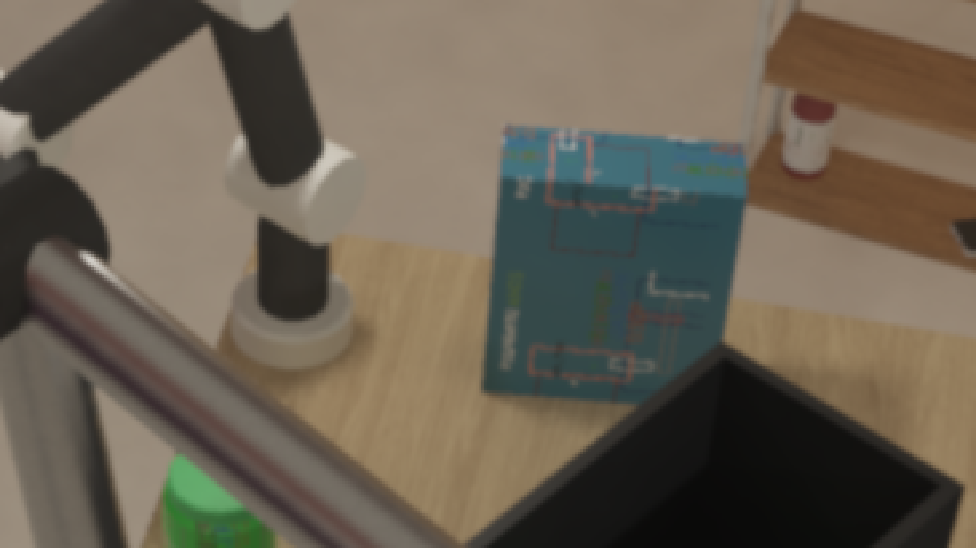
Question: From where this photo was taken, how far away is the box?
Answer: around 7 feet

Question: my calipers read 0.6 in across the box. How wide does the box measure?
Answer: Roughly 0.6 feet. The 0.6 in figure must have the wrong number or unit.

